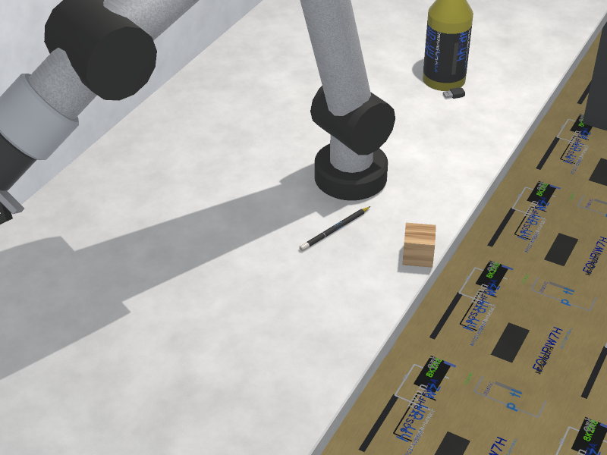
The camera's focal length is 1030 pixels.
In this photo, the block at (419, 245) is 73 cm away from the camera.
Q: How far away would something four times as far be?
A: 292 cm
